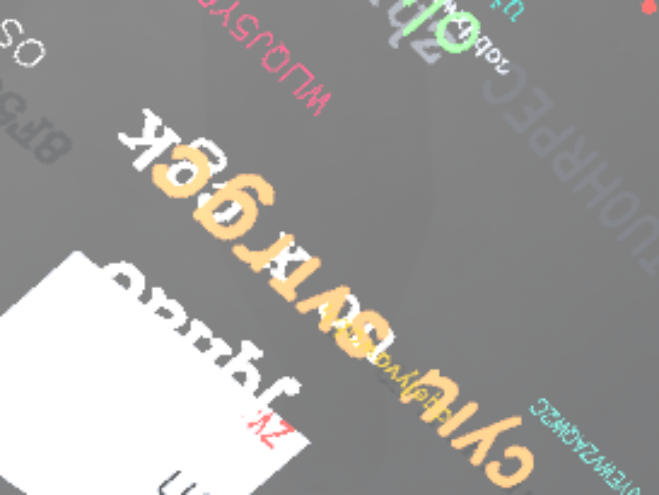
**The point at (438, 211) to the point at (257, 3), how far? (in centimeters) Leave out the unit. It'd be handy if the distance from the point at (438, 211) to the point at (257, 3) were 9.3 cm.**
10.6

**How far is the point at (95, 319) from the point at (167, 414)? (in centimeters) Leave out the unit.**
4.9

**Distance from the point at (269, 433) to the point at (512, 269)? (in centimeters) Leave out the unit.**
11.5

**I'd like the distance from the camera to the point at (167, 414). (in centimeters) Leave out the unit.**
63.5

